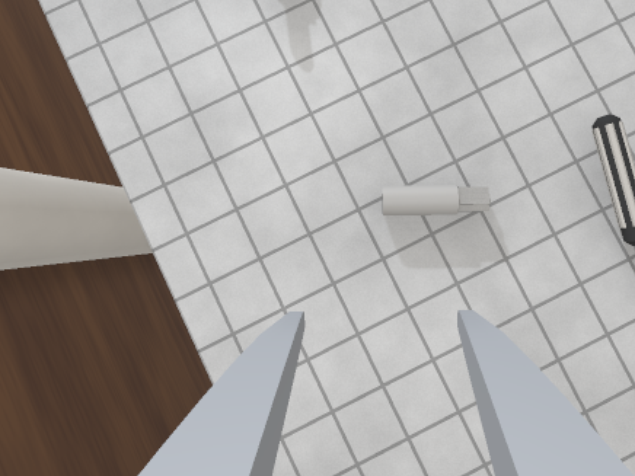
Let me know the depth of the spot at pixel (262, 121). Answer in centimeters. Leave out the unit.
20.9
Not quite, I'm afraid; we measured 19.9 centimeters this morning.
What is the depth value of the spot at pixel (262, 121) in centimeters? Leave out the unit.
19.9
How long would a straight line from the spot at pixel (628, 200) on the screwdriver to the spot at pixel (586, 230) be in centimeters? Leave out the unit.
2.3
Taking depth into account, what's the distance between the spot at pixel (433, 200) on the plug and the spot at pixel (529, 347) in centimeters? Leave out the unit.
8.4
